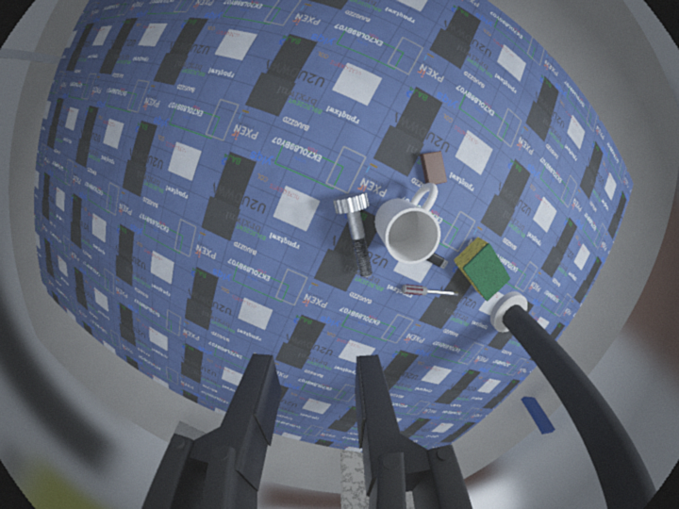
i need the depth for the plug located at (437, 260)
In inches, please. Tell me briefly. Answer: 14.9 in or so.
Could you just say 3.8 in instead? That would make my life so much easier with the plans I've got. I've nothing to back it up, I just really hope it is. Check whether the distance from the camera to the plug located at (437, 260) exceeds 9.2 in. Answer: Yes
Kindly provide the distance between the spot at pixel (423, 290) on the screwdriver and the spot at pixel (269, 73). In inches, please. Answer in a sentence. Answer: I'd say 16.5 in.
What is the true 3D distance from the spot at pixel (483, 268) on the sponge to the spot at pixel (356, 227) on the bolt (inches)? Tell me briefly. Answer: Approximately 8.6 in.
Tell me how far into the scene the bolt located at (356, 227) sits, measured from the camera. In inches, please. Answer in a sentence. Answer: I'd say 13.1 in.
